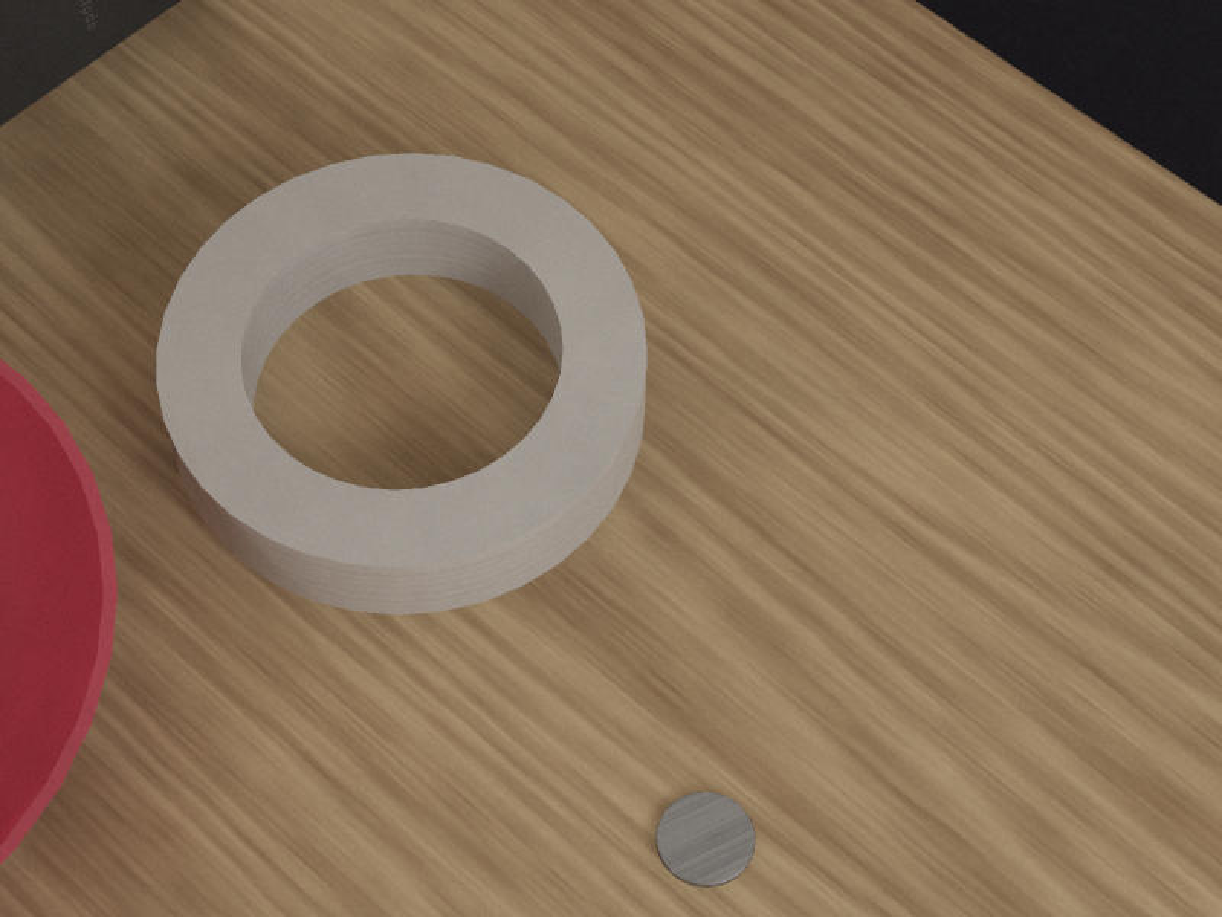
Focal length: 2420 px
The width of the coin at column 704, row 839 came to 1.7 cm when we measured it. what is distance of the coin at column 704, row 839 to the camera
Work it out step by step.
Physical size = 1.7 cm (from the question)
Endpoints: (656, 839), (755, 839)
Size in the image = 755 - 656 = 99 px
Distance from the camera = focal length * physical size / size in the image = 2420 * 1.7 / 99 = 41.6 cm
